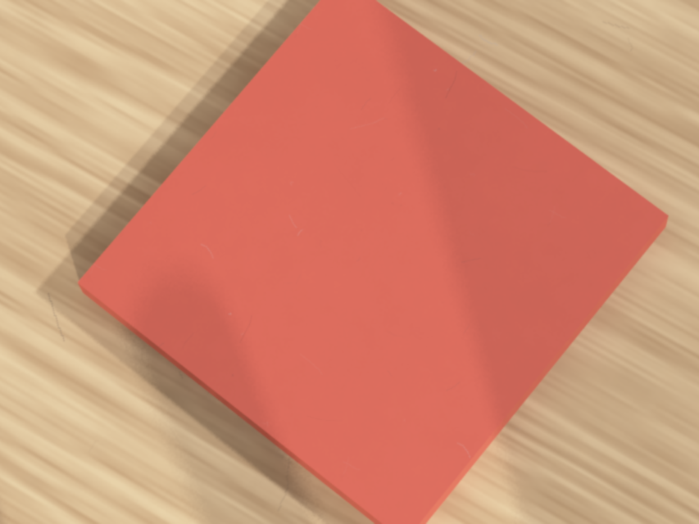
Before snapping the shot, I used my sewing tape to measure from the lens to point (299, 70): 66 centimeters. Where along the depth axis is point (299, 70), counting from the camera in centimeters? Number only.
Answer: 66
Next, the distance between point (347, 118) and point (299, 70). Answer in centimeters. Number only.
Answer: 1.8
